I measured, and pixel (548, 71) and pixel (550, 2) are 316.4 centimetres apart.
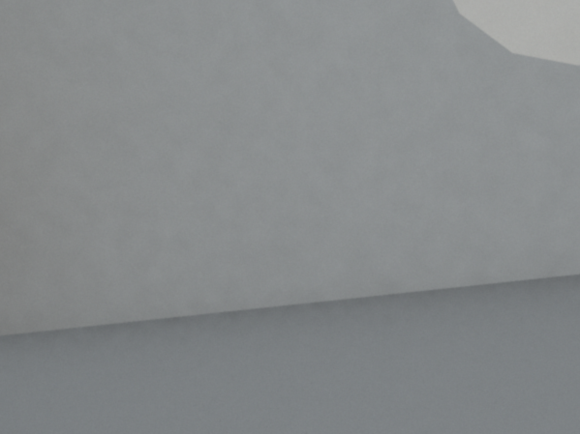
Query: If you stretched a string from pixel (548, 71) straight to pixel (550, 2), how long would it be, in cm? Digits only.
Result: 316.4
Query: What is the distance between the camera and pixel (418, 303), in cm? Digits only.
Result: 390.9
